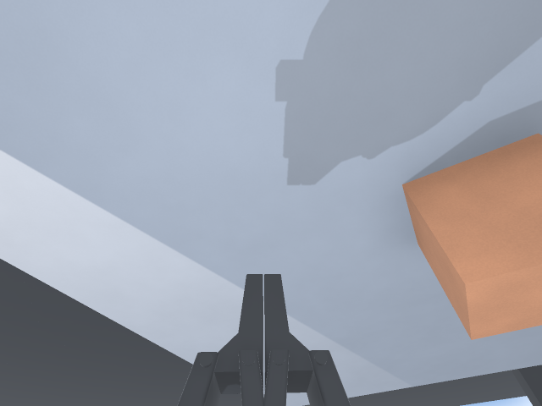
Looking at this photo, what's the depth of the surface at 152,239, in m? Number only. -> 0.197
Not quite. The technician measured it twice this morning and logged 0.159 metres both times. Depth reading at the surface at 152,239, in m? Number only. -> 0.159
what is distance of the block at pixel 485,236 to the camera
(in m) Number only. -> 0.103
